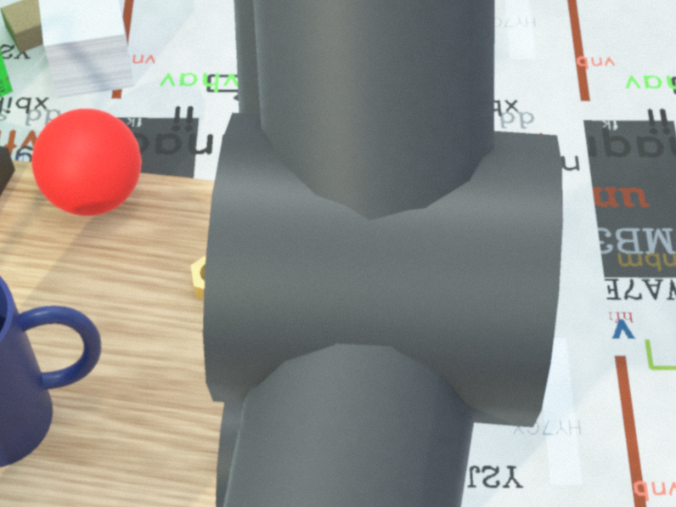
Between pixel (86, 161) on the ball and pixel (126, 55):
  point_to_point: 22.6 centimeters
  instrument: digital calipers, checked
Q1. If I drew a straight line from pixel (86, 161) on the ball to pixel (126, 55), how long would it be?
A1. 22.6 centimeters

